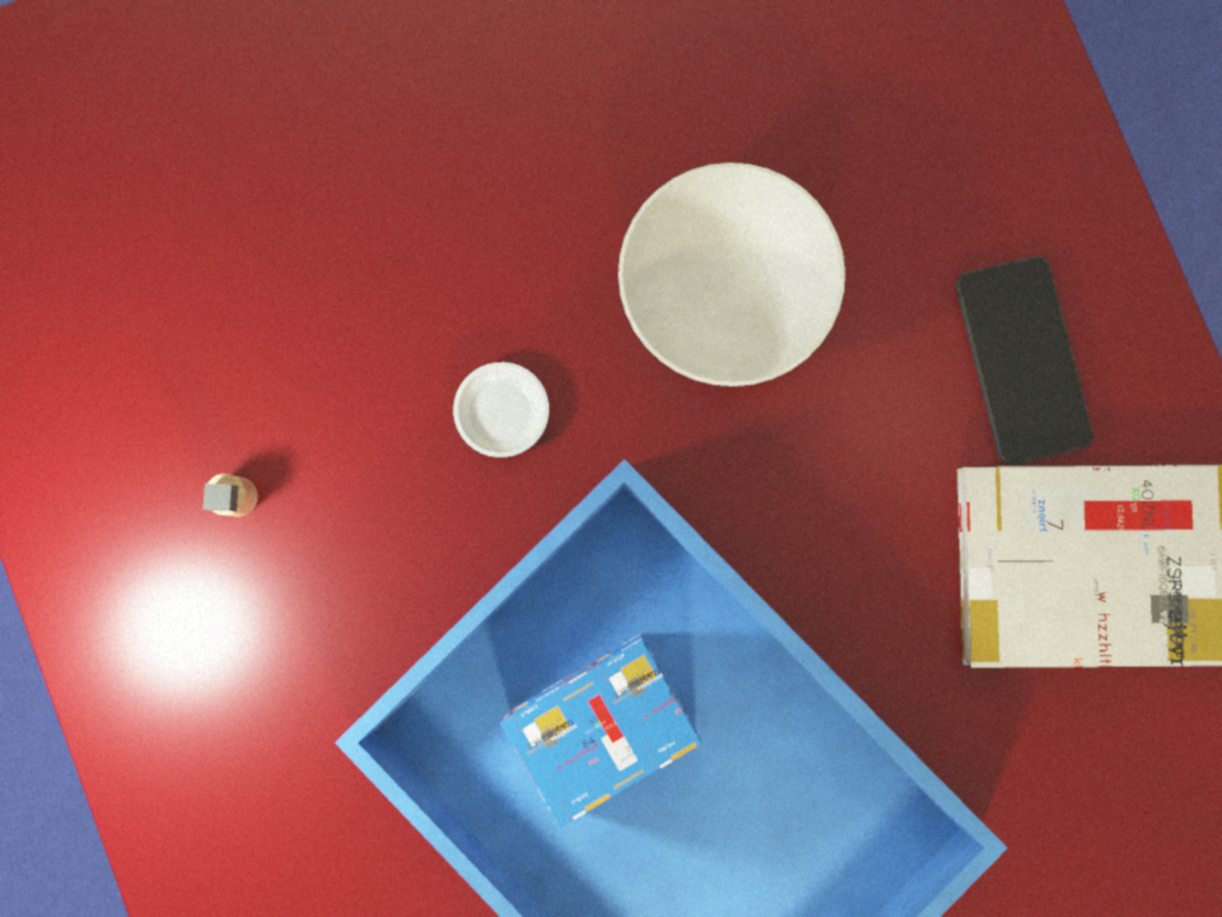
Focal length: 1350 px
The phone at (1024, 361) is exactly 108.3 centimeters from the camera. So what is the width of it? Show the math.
Distance from the camera ≈ 108.3 cm, as given
Edges: (976, 372), (1071, 348)
Size in the image = √((1071 - 976)² + (372 - 348)²) = 98 px
Physical size = distance from the camera · size in the image / focal length = 108.3 · 98 / 1350 = 7.9 cm
